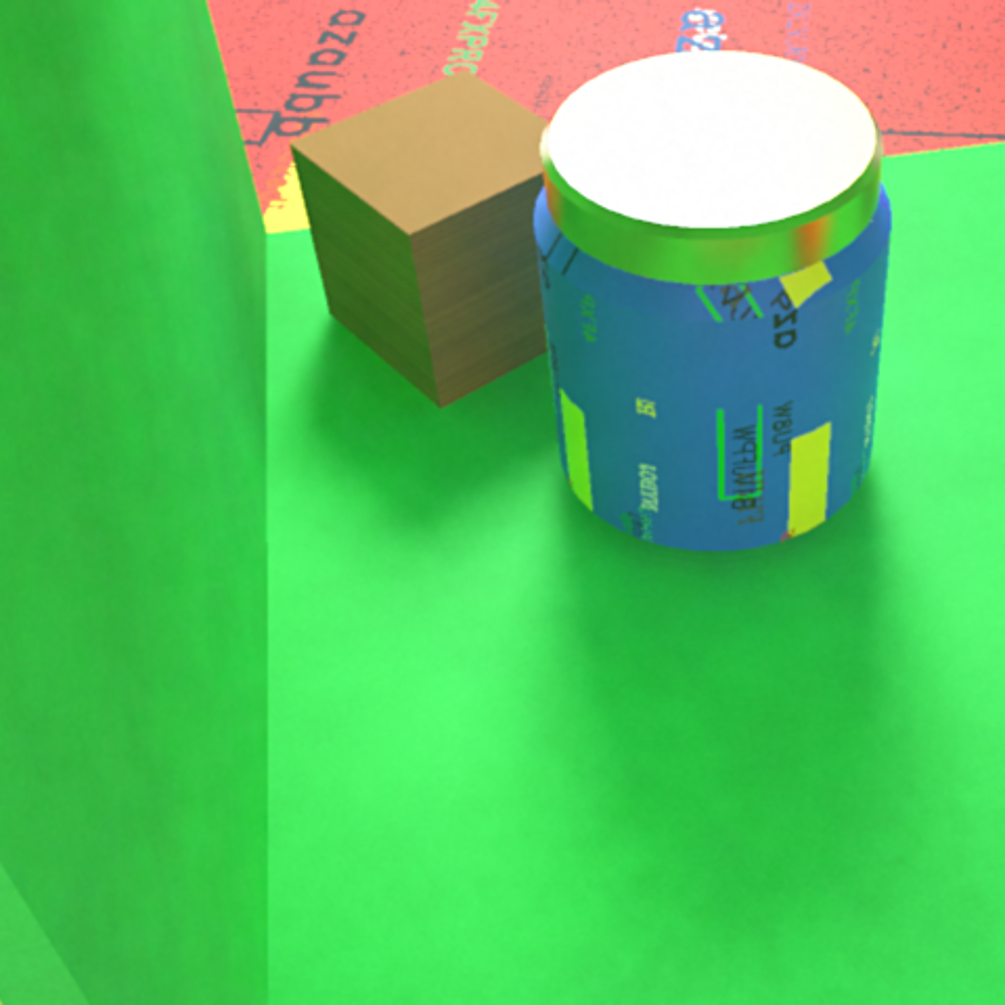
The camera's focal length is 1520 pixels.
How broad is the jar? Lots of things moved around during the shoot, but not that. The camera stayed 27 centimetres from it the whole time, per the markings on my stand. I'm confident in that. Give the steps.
Distance from the camera = 27.0 cm, as given
Edges: (543, 301), (884, 301)
Size in the image = 884 − 543 = 341 px
Actual size = distance from the camera × size in the image / focal length = 27.0 × 341 / 1520 = 6.1 cm
